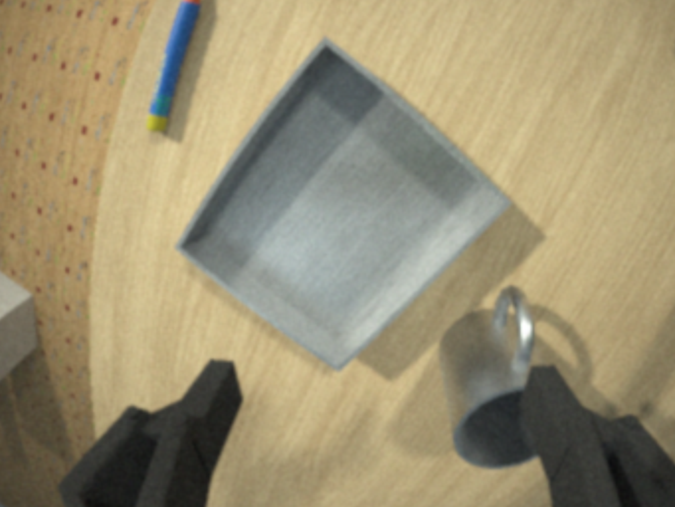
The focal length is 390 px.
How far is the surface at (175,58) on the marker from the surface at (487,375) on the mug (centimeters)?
26.8

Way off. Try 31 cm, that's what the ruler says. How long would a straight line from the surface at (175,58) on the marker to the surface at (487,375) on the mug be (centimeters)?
31

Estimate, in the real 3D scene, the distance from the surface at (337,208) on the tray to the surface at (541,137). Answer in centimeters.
15.9

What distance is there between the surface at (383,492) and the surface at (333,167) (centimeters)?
36.9

